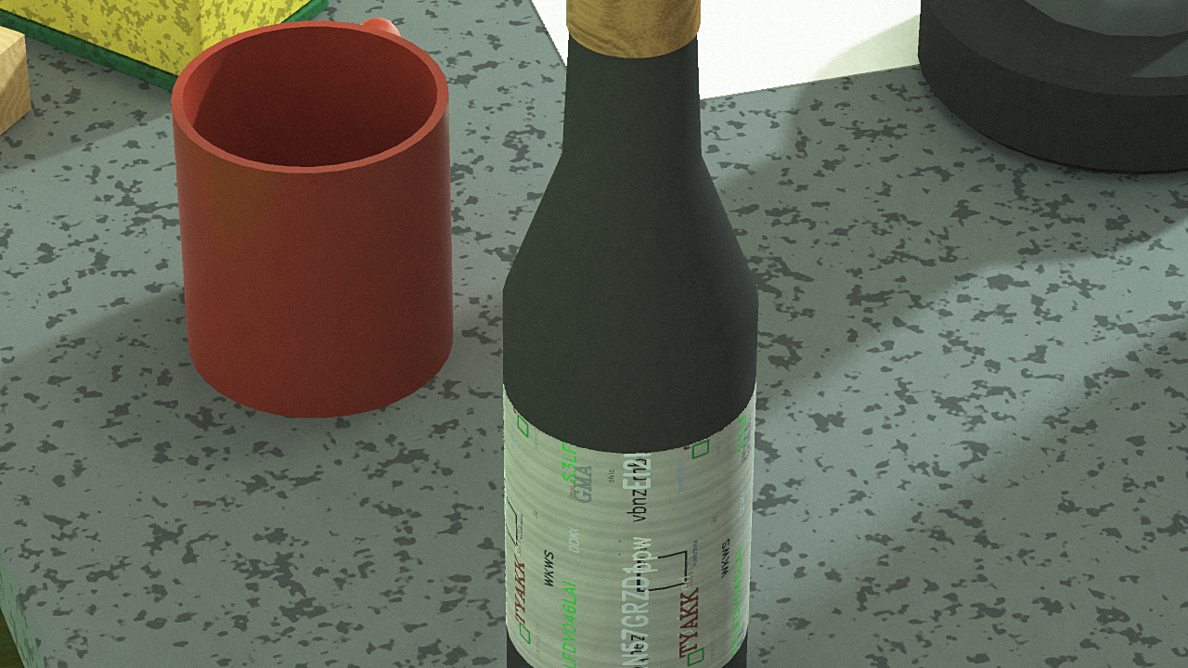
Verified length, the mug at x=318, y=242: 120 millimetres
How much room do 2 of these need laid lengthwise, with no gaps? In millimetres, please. 240
